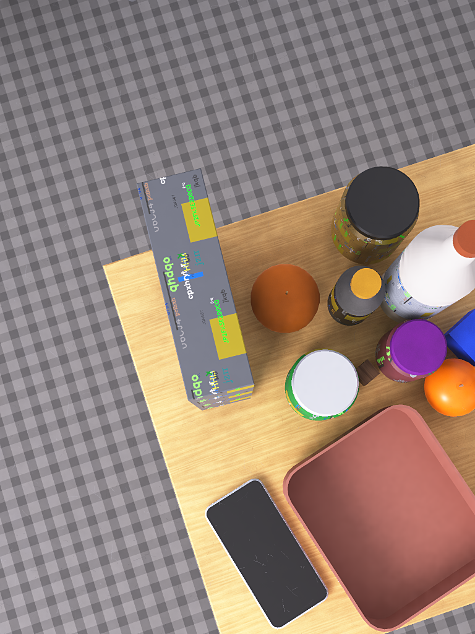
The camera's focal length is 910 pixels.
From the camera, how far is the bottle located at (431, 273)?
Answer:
854 millimetres.
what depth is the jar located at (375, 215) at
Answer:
944 millimetres.
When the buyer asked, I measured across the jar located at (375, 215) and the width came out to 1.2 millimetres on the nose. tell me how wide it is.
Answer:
Roughly 81 millimetres. The 1.2 millimetres figure must have the wrong number or unit.
